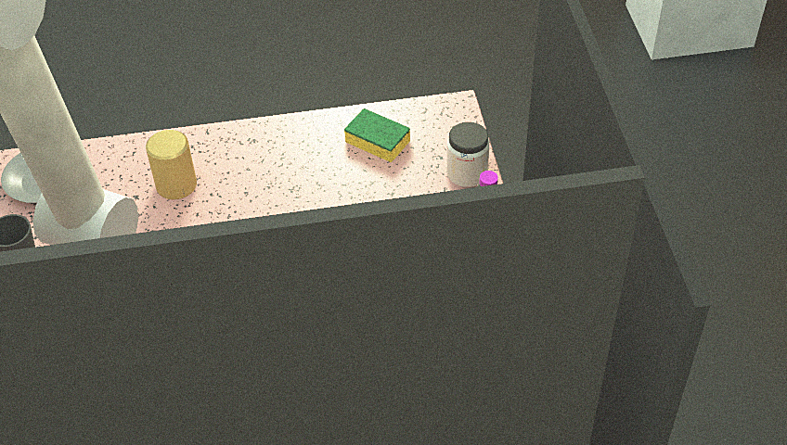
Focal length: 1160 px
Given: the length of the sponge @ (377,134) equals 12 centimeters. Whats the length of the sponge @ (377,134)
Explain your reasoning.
Actual size = 12.0 cm (given)
There's nothing to calculate: the length is 12.0 cm.
